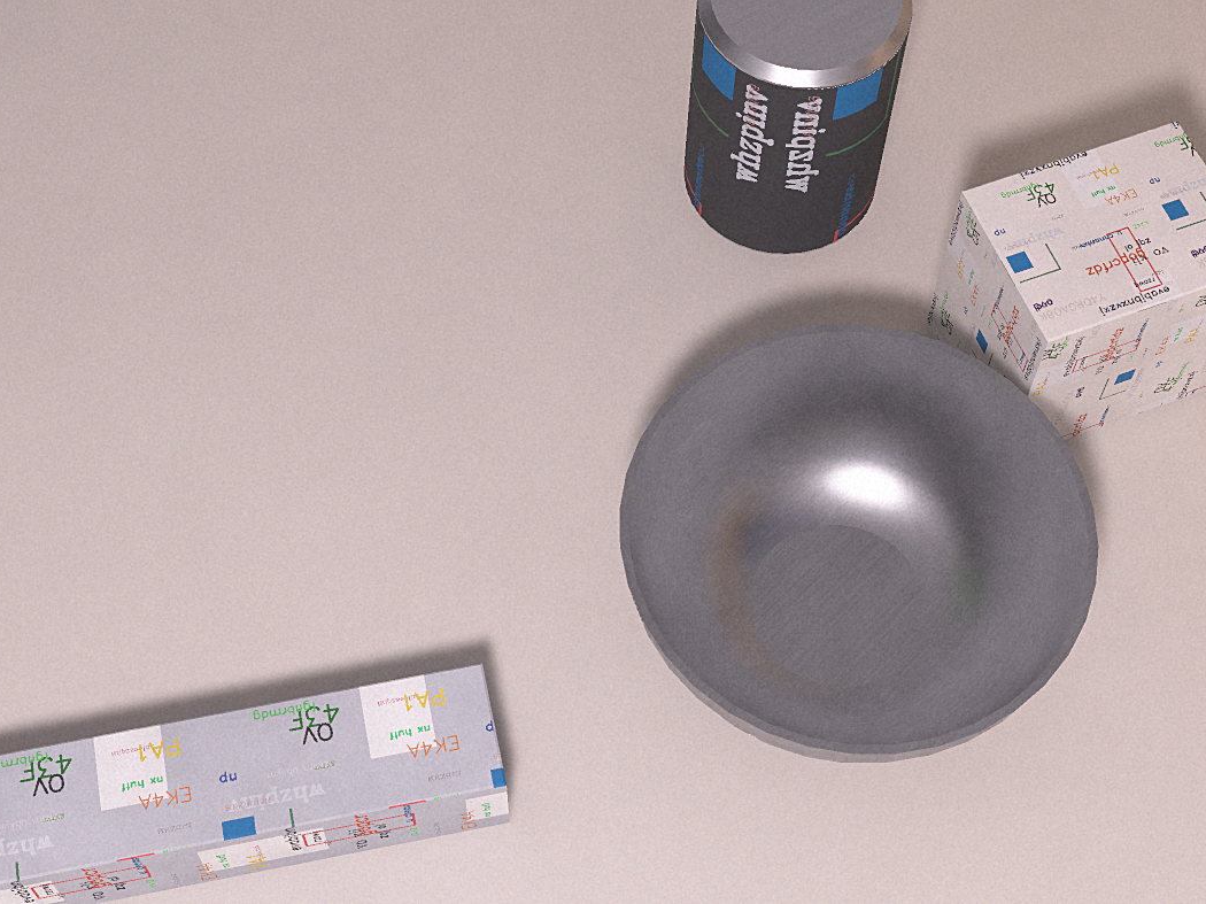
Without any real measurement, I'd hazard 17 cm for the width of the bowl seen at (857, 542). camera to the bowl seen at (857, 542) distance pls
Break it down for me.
Physical size ≈ 15.3 cm
Endpoints: (620, 543), (1097, 543)
Size in pixels = 1097 - 620 = 477 px
Focal length ≈ 2180 px
Depth = focal length · physical size / size in pixels = 2180 · 15.3 / 477 = 69.9 cm
